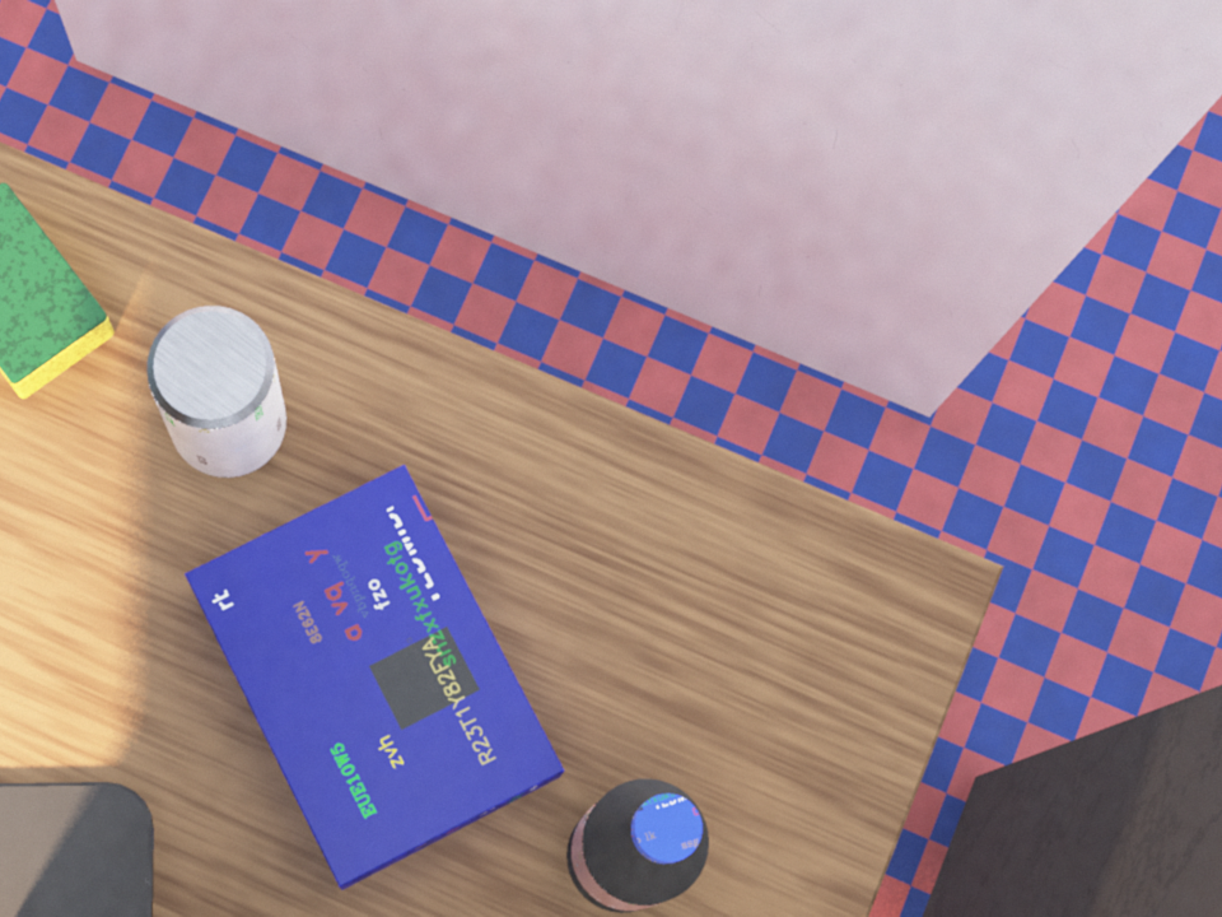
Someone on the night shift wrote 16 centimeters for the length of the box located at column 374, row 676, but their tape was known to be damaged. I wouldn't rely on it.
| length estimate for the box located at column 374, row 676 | 18.8 centimeters |
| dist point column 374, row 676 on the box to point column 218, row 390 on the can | 17.9 centimeters |
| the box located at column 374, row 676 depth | 121.3 centimeters |
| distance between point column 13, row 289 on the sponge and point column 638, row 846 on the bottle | 49.1 centimeters |
